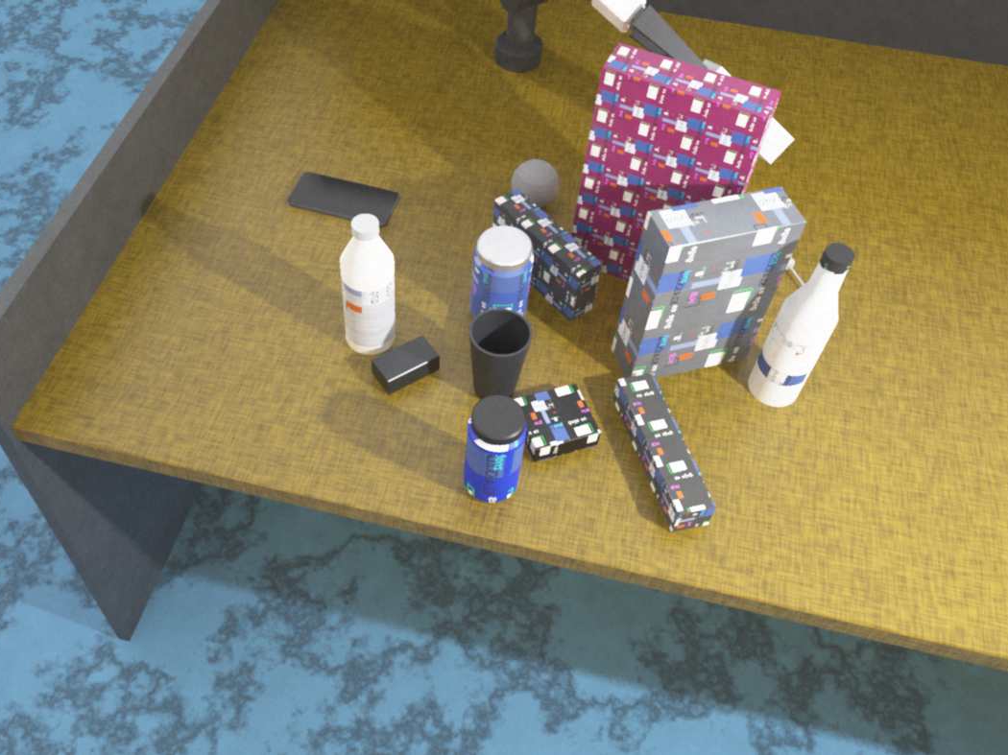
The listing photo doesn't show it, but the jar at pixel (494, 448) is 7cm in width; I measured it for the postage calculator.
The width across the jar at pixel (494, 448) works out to 7cm.
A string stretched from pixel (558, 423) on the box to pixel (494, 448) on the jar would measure 18cm.
